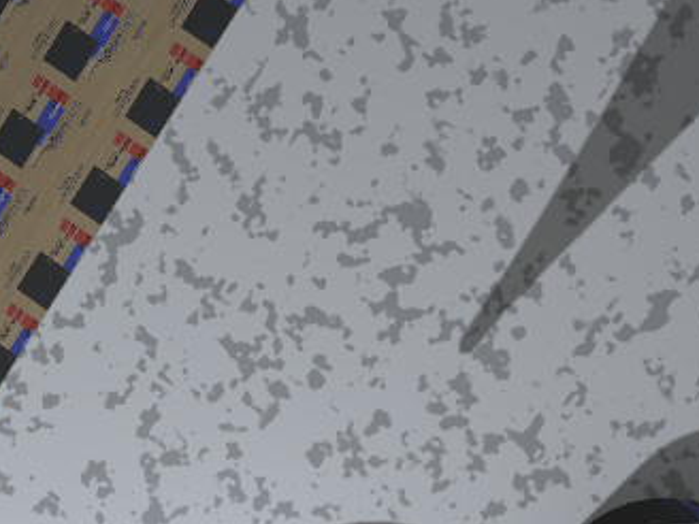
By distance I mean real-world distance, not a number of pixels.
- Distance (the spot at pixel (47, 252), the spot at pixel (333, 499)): 40 in
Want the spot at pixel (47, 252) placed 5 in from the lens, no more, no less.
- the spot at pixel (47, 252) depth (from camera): 43 in
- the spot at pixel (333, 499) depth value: 8 in
